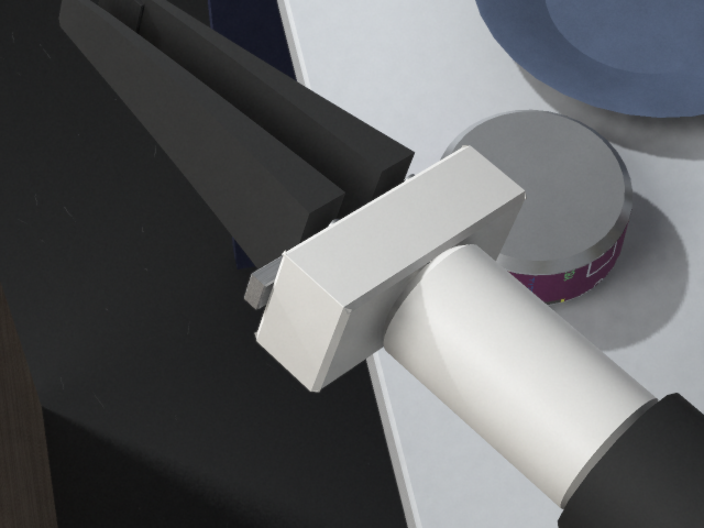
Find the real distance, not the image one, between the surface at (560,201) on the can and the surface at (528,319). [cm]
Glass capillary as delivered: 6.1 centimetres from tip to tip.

25.5

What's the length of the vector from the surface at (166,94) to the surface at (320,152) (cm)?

5.1

